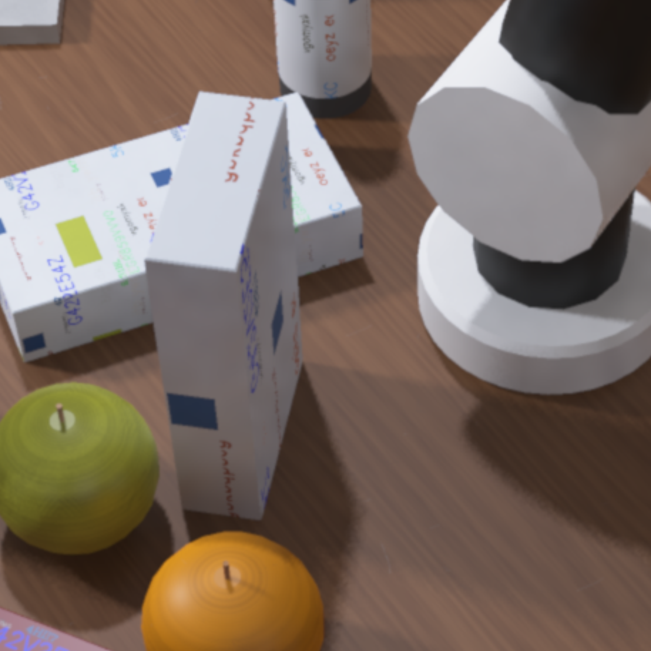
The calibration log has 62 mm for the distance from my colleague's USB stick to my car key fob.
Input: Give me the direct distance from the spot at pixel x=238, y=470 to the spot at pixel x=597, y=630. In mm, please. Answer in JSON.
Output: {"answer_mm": 173}
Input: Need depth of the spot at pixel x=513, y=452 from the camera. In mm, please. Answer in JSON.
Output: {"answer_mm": 957}
